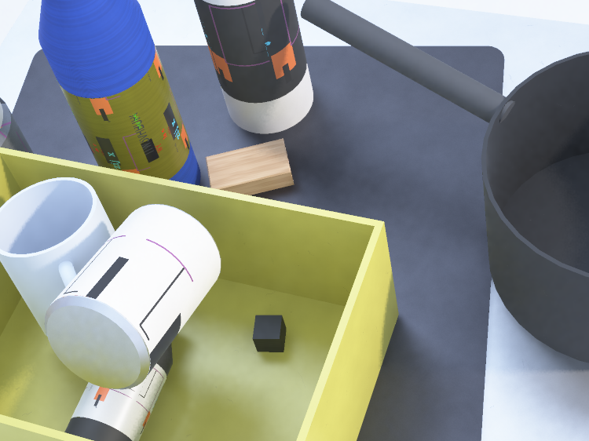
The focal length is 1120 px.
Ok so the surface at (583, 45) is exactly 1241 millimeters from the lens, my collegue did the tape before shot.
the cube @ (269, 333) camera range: 1052 millimeters
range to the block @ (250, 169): 1178 millimeters
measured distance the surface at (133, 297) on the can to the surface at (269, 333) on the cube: 208 millimeters
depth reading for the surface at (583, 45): 1241 millimeters
